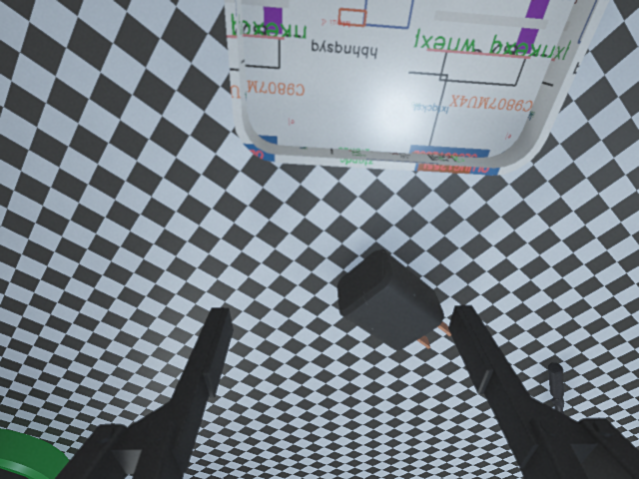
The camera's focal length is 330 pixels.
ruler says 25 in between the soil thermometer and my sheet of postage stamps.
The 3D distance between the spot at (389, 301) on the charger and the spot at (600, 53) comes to 4 in.
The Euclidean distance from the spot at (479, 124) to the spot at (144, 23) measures 5 in.
